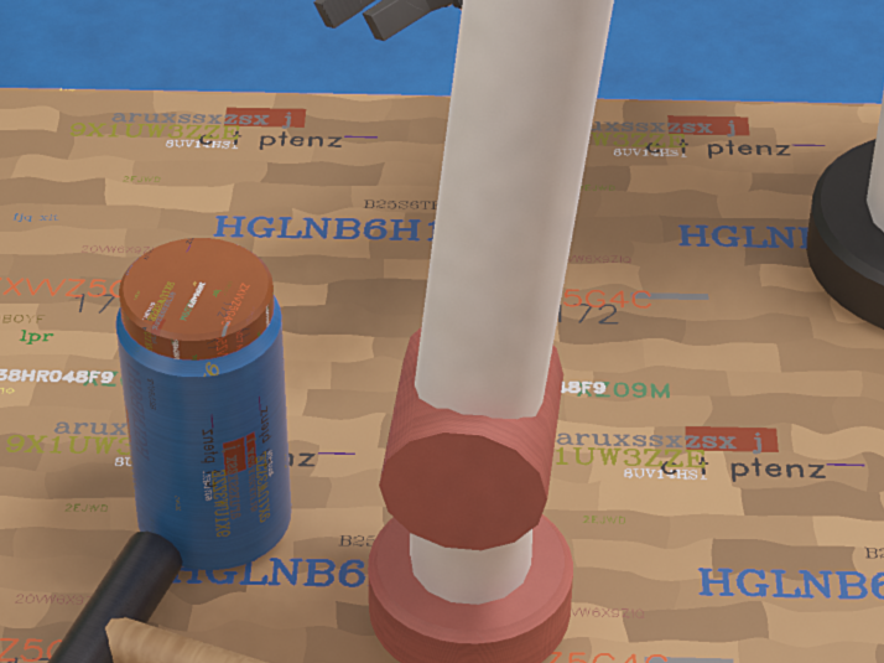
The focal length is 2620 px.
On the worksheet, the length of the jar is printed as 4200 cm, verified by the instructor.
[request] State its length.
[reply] I think there's been a mix-up: it looks like 15 cm, not 4200 cm.
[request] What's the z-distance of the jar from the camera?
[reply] 111 cm.
